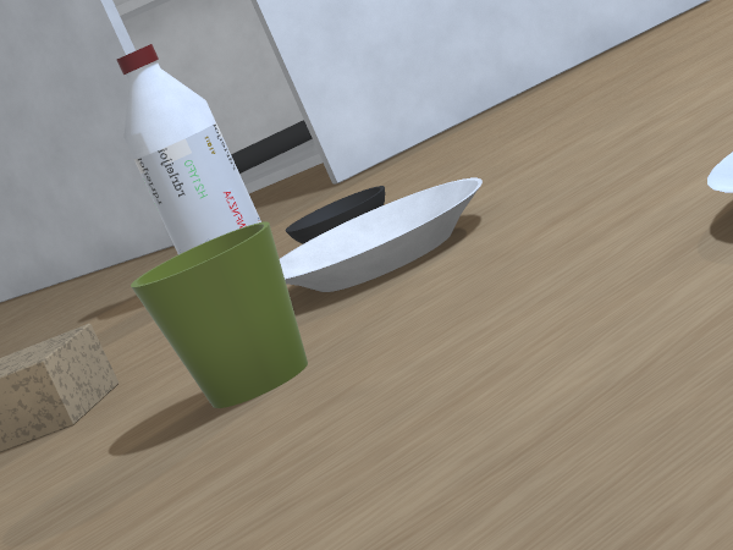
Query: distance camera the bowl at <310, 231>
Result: 47.8 in.
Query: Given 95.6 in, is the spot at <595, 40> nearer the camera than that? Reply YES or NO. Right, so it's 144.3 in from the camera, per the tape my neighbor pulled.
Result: NO.
